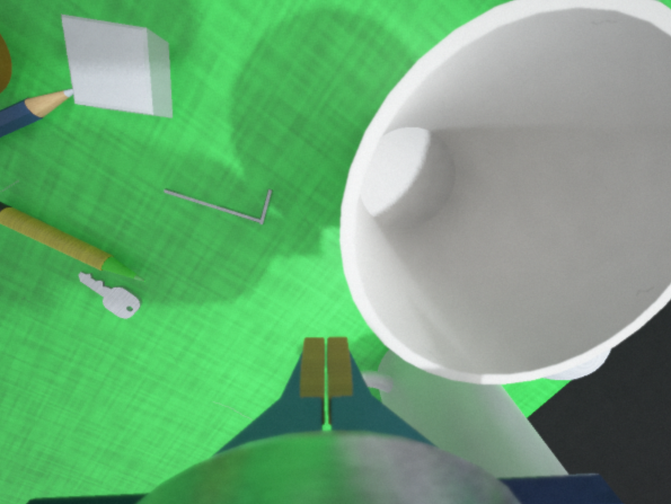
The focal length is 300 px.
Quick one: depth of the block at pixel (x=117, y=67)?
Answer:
12.9cm or so.
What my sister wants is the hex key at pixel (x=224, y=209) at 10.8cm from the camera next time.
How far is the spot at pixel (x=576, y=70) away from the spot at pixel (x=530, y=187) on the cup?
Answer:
The distance is about 5.1cm.
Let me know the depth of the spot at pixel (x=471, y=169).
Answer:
Around 15.1cm.
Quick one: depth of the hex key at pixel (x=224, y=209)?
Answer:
About 17cm from the camera.
